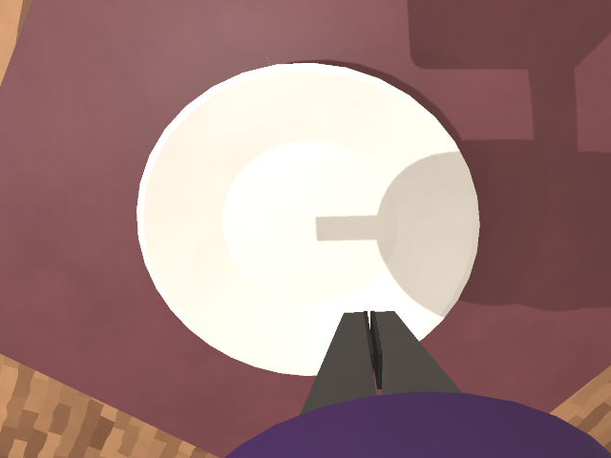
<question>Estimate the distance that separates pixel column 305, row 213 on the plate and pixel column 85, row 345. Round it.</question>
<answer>roughly 17 centimeters</answer>
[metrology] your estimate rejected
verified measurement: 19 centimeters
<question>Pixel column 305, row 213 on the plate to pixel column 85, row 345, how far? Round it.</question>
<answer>19 centimeters</answer>
